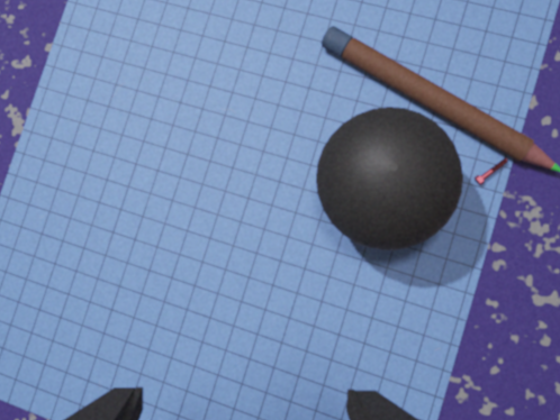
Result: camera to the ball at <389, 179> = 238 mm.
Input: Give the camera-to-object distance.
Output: 238 mm
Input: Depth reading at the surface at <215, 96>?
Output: about 319 mm
